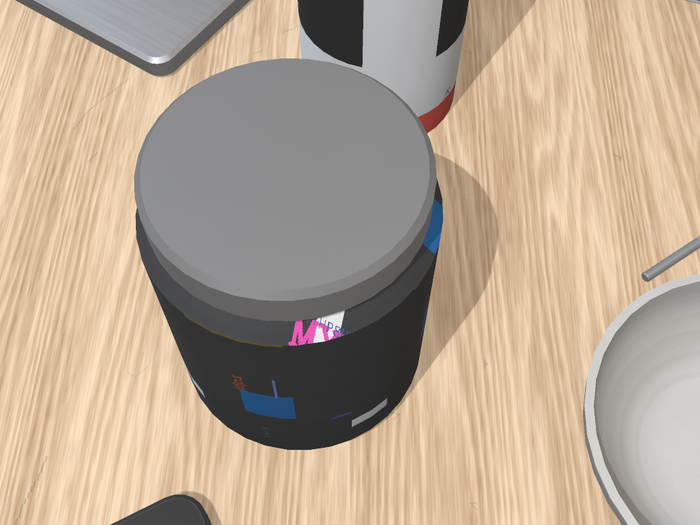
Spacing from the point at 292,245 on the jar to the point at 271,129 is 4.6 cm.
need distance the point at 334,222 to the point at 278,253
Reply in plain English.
I get 2 cm.
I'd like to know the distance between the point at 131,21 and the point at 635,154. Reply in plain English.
28.6 cm
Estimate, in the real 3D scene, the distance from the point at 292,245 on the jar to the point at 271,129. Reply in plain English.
Straight line: 4.6 cm.
